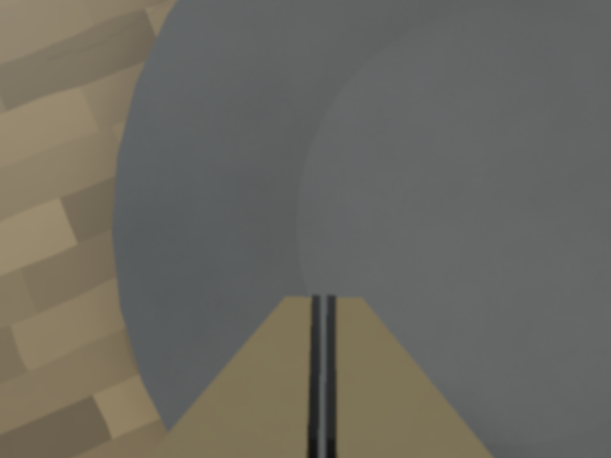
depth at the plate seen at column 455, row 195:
0.181m
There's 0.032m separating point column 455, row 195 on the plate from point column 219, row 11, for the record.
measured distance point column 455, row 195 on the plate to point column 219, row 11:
0.032m
